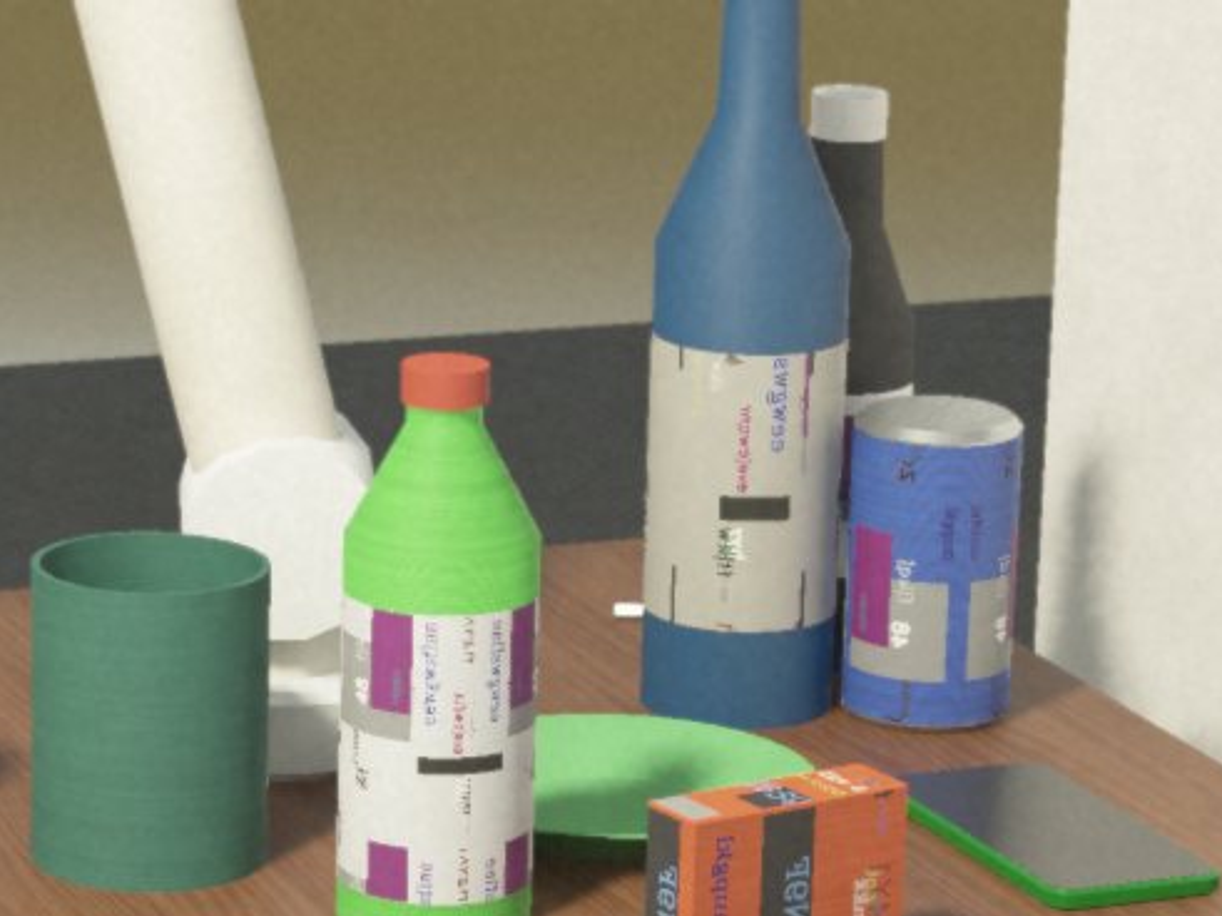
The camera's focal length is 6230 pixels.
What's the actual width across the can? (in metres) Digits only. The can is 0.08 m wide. 0.08
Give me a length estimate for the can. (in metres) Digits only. 0.16
